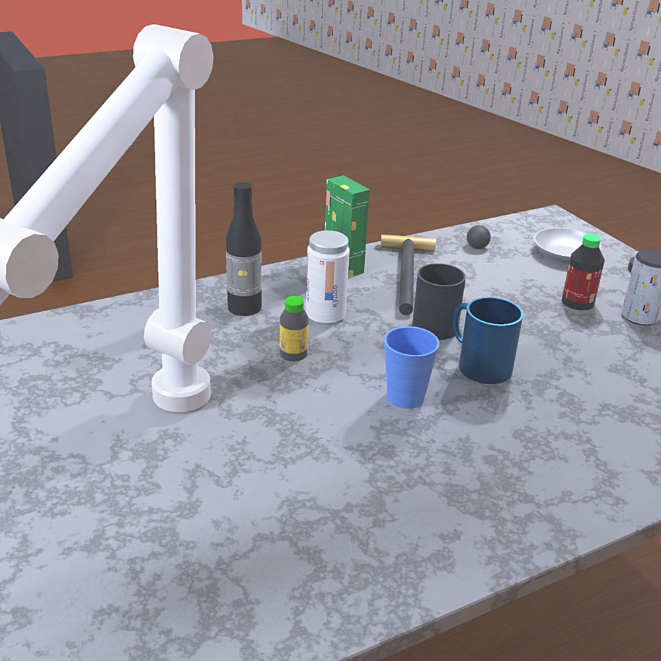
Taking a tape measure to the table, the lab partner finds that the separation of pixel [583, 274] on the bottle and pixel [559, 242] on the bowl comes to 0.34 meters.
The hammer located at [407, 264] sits 2.02 meters from the camera.
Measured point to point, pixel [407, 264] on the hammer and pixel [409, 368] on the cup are 0.53 meters apart.
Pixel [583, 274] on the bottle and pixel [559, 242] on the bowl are 0.34 meters apart.
